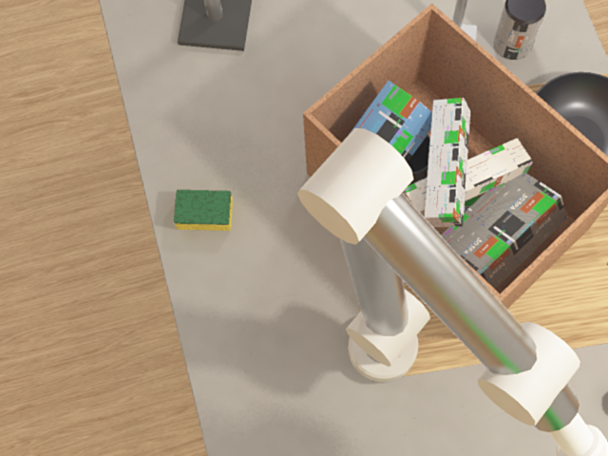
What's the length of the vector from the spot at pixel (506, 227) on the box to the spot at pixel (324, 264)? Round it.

12 inches

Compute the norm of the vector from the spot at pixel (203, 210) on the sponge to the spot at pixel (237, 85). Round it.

10 inches

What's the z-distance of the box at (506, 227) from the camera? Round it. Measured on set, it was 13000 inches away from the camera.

Roughly 56 inches. The 13000 inches figure must have the wrong number or unit.

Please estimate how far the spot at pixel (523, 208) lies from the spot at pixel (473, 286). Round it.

18 inches

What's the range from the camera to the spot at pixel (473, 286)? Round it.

40 inches

